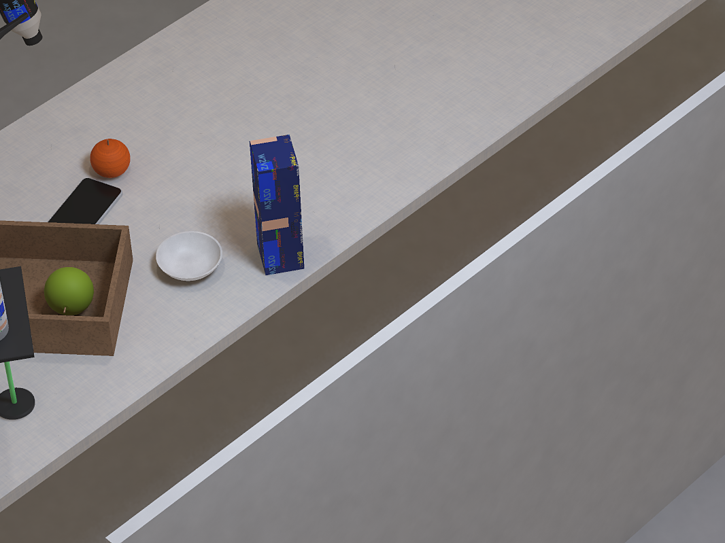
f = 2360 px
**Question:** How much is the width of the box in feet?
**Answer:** 0.2 feet

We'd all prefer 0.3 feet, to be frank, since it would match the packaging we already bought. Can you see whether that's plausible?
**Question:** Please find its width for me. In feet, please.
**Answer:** 0.2 feet

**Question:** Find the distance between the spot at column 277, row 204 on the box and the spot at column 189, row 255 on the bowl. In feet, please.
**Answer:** 0.7 feet

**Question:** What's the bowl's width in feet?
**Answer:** 0.3 feet

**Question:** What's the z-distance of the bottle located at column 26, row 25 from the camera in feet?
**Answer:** 12.4 feet

